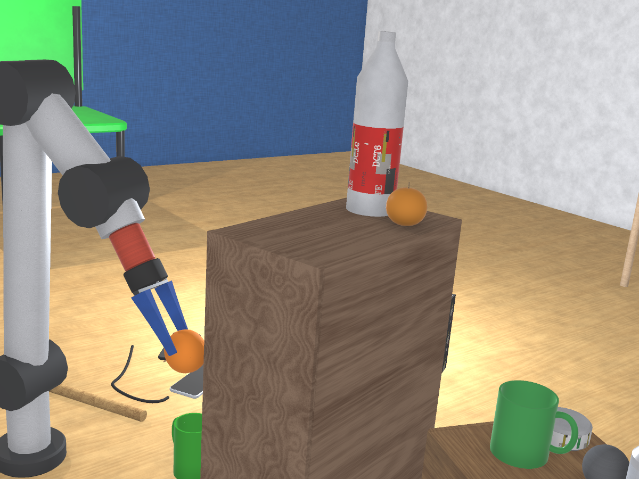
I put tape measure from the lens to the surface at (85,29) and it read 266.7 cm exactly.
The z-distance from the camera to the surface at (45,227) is 95.2 cm.
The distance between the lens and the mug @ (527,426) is 82.1 cm.
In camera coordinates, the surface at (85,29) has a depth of 266.7 cm.
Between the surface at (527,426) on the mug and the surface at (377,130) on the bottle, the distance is 39.2 cm.
